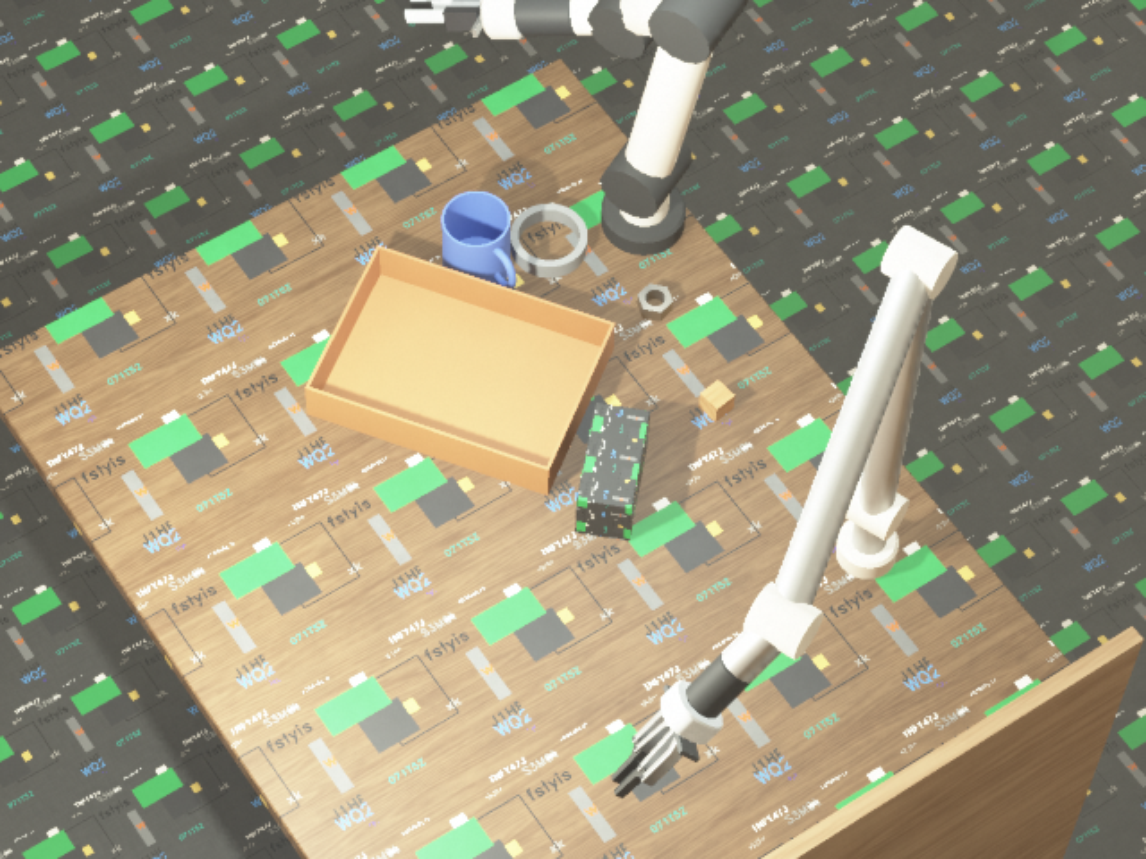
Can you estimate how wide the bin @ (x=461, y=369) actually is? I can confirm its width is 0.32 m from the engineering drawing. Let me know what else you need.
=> 0.32 m
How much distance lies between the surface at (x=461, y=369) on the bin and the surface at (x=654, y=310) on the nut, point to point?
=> 0.24 m
